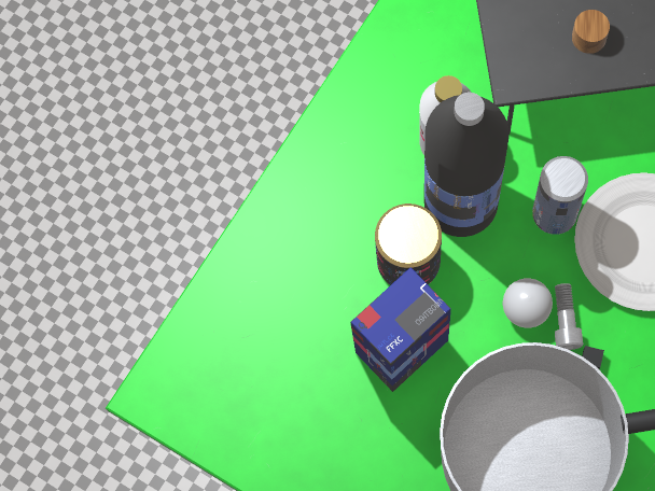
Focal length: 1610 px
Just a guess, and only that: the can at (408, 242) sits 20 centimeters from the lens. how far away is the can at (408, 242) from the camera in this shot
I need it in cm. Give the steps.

True size ≈ 7.2 cm
Endpoints: (375, 244), (441, 244)
Apparent size = 441 − 375 = 66 px
Depth = focal length × true size ÷ apparent size = 1610 × 7.2 ÷ 66 = 175.6 cm
